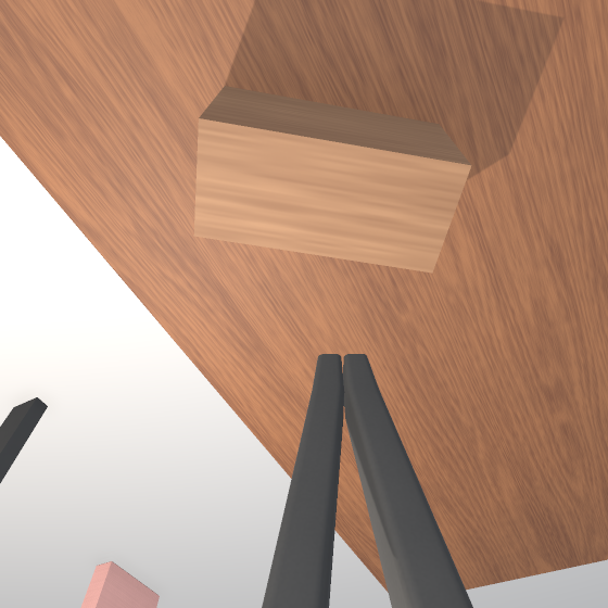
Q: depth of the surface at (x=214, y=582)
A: 206 cm
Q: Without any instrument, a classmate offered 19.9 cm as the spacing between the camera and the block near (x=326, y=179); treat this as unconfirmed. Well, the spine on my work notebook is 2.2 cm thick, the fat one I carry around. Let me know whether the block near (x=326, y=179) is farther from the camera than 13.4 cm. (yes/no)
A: yes
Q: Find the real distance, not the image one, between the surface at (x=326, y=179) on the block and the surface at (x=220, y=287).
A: 13.6 cm
